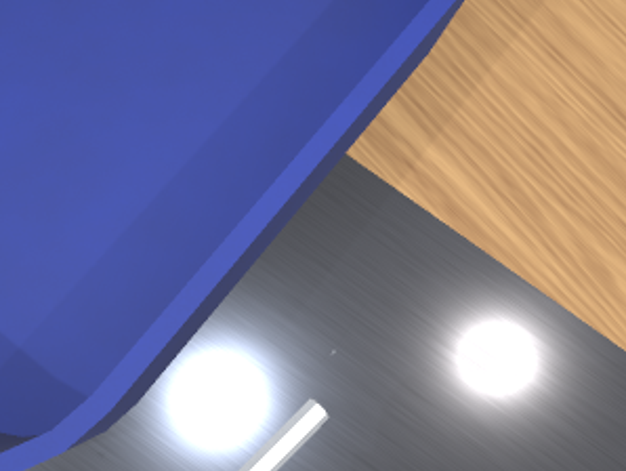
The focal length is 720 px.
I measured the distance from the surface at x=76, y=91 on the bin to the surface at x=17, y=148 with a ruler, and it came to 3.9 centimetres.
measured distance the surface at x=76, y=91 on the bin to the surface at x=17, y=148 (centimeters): 3.9
